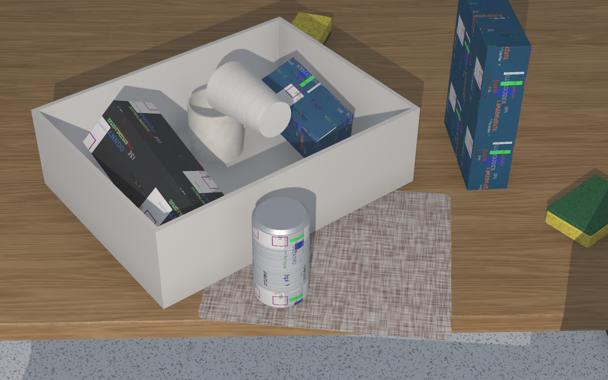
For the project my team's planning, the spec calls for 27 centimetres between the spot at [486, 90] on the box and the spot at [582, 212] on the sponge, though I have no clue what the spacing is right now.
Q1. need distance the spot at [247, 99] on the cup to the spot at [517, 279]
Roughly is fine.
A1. 40 centimetres or so.

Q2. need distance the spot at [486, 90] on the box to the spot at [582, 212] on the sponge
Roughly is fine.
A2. The distance is about 20 centimetres.

